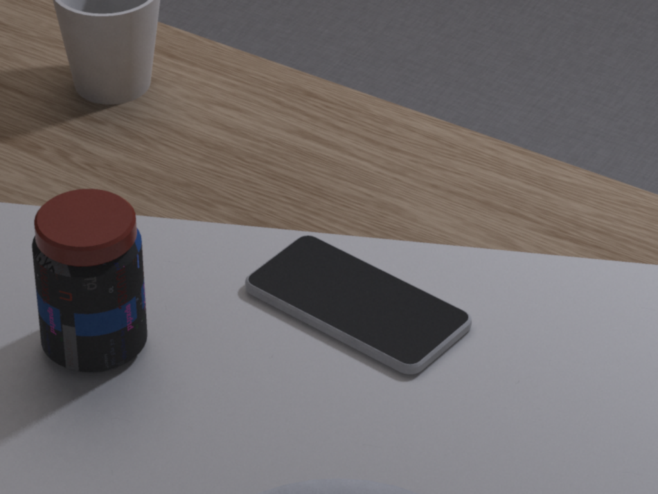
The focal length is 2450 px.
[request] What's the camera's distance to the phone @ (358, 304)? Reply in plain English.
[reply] 5.1 feet from the camera.
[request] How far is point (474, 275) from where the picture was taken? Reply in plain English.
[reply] 5.2 feet.
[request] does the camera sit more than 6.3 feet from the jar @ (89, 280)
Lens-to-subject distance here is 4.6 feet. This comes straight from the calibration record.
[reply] no
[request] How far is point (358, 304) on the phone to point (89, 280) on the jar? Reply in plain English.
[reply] 0.6 feet
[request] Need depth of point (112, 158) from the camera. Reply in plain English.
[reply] 5.3 feet from the camera.
